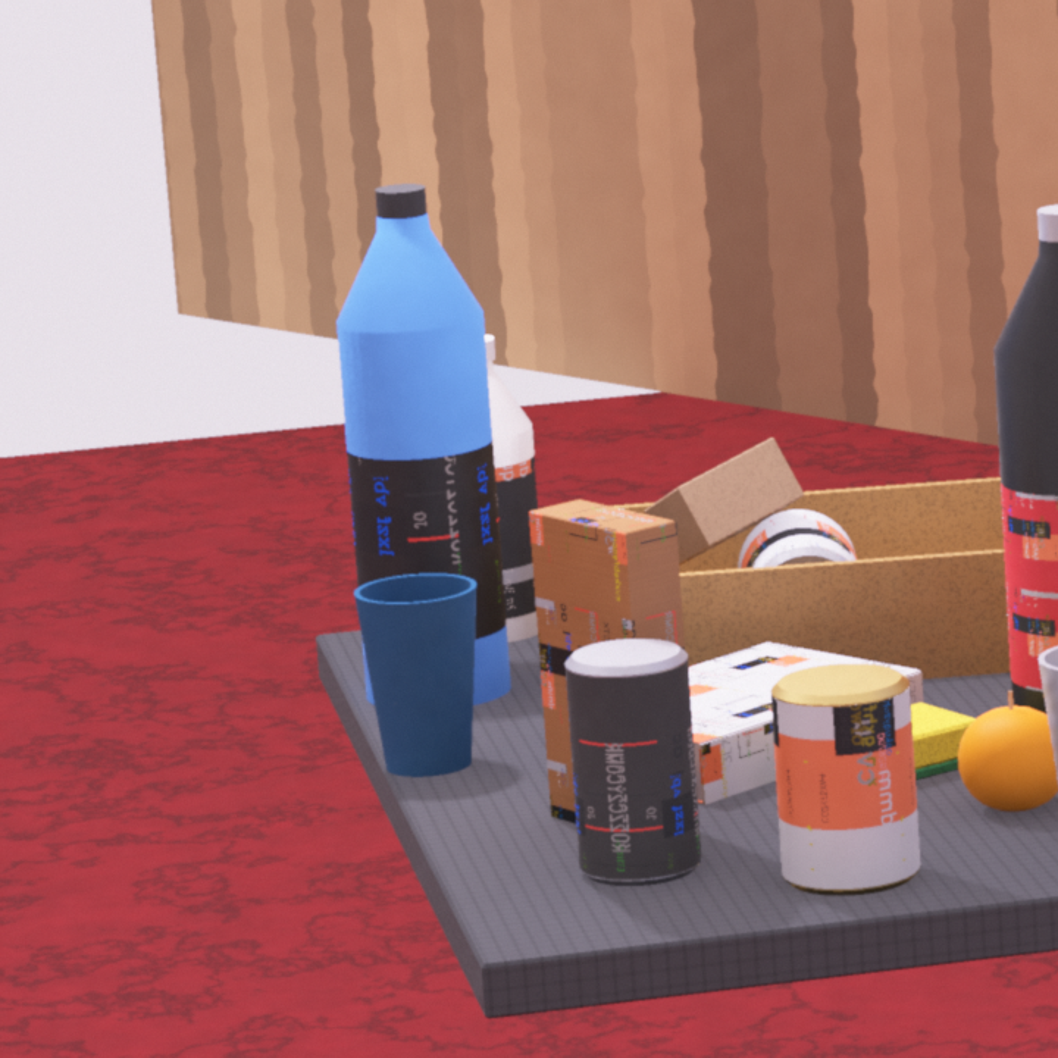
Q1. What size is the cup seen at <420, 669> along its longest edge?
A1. 0.4ft.

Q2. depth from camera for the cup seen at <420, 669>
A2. 11.1ft.

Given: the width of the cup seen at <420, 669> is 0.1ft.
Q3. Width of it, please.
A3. 0.1ft.

